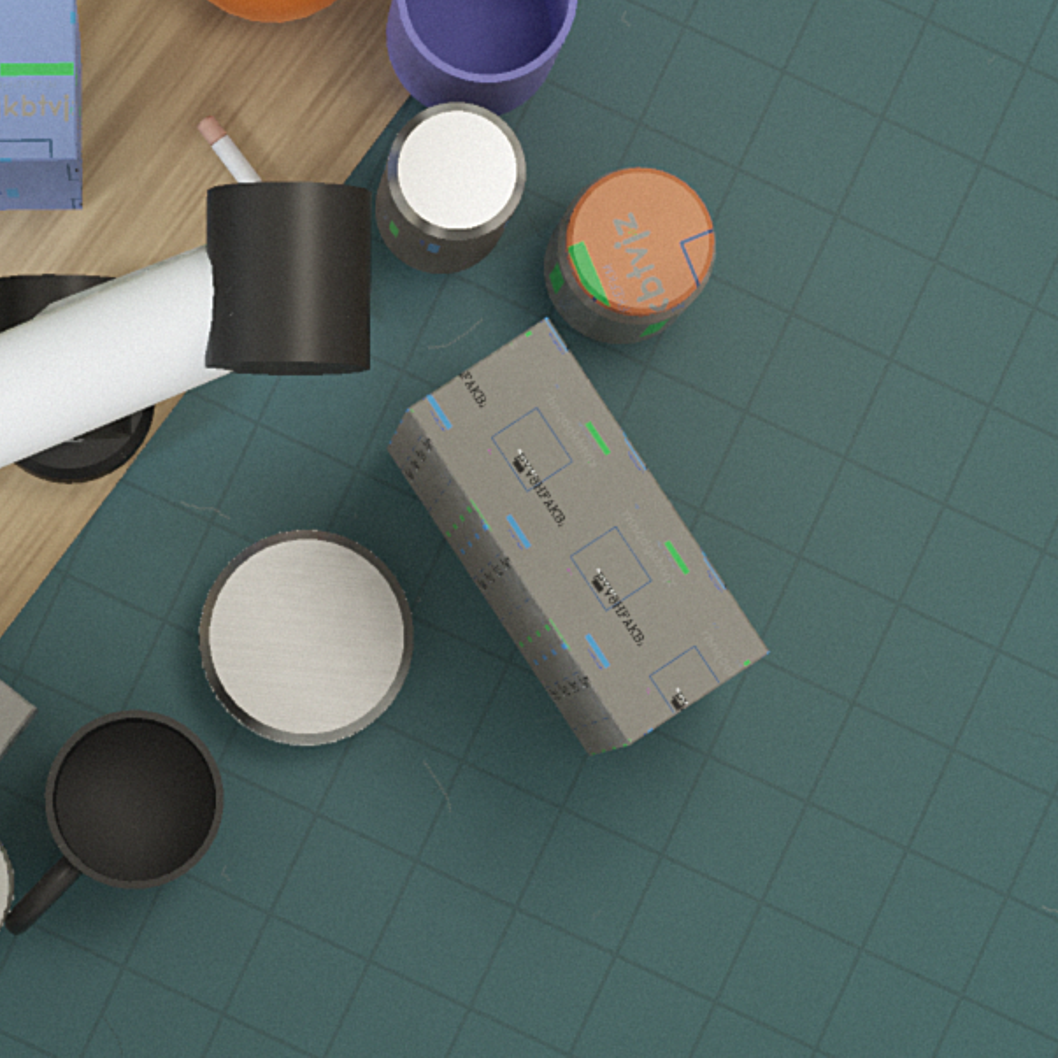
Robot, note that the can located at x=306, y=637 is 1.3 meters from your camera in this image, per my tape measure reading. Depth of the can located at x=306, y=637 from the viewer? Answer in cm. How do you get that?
Depth = 130.0 cm, as given
Answer: 130.0 cm
